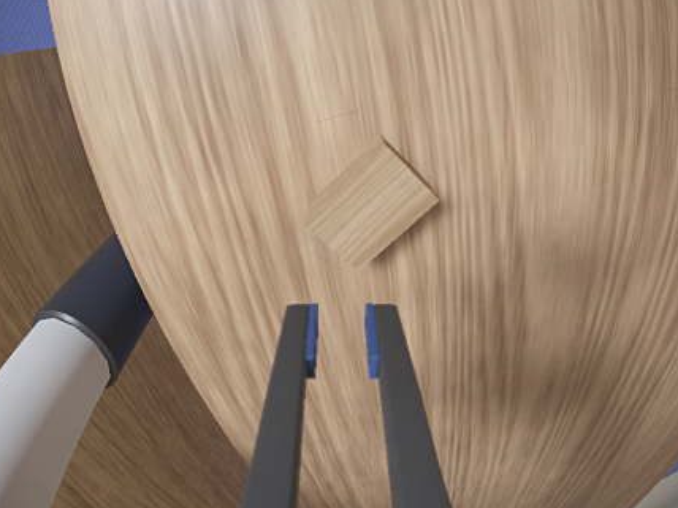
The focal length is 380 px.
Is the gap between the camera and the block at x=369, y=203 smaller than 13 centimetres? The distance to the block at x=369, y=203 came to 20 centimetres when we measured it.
No
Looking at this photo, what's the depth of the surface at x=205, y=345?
That's 29 centimetres.
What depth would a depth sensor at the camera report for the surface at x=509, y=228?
23.9 centimetres.
